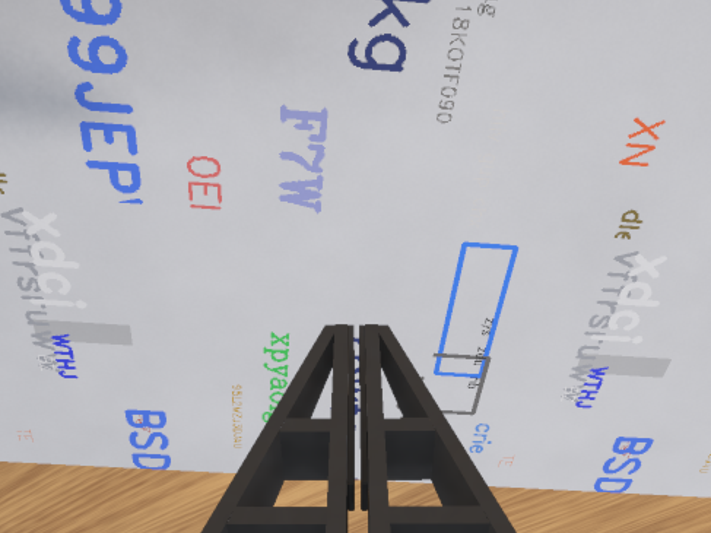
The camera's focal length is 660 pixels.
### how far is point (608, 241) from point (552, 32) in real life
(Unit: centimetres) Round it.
6

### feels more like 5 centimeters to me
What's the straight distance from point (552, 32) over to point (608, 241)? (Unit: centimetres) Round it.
6

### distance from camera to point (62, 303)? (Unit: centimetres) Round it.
20

